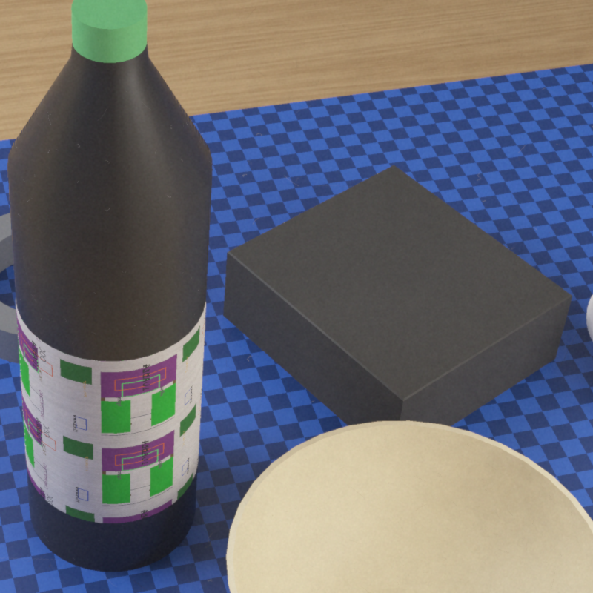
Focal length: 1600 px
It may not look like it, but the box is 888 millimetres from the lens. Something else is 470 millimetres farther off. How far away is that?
1358 millimetres
